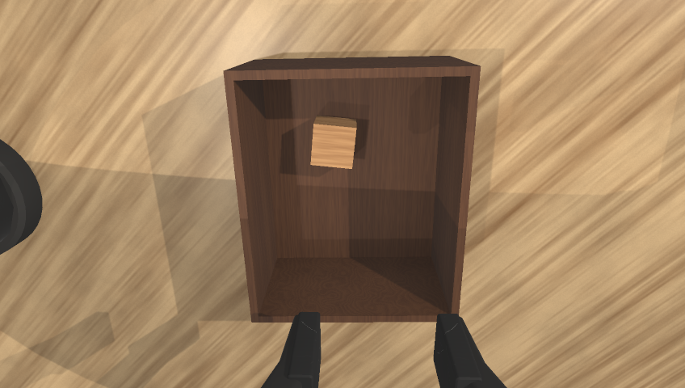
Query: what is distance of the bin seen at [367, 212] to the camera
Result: Close to 30.5 cm.
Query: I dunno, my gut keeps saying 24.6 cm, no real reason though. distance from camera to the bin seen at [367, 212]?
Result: Looks like 30.5 cm.
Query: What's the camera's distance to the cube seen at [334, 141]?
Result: Around 26.2 cm.
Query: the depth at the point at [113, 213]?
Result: The depth is 31.3 cm.
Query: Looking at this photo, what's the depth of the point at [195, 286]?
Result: The camera is 33.3 cm from the point at [195, 286].
